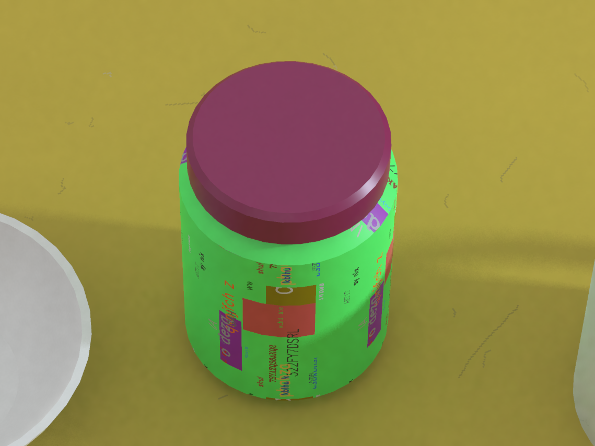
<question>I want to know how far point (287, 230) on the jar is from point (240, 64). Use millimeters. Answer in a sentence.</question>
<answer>It comes to 174 mm.</answer>
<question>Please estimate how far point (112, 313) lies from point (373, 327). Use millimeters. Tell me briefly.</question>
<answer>Roughly 93 mm.</answer>
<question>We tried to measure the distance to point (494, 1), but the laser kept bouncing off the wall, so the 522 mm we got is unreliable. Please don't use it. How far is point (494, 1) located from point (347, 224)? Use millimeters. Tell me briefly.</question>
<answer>Straight line: 201 mm.</answer>
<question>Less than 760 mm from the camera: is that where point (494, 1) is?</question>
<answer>No</answer>
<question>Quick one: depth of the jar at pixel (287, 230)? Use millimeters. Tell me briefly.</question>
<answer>Close to 752 mm.</answer>
